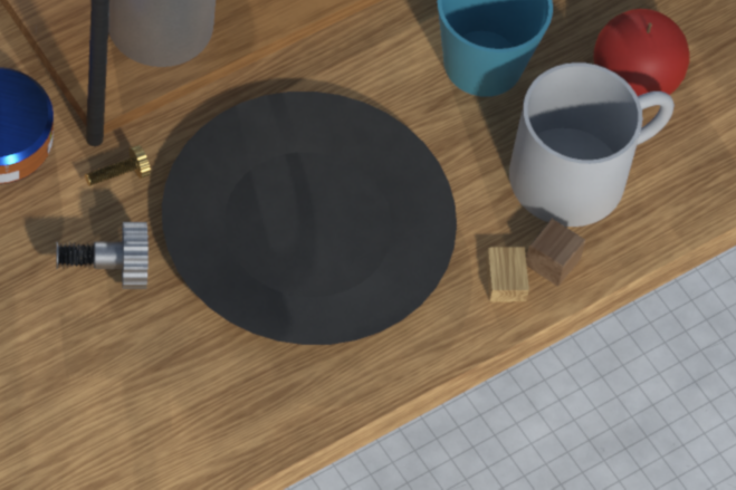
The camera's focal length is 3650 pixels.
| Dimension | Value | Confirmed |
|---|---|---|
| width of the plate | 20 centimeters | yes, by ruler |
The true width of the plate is 20 centimeters.
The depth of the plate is 249 centimeters.
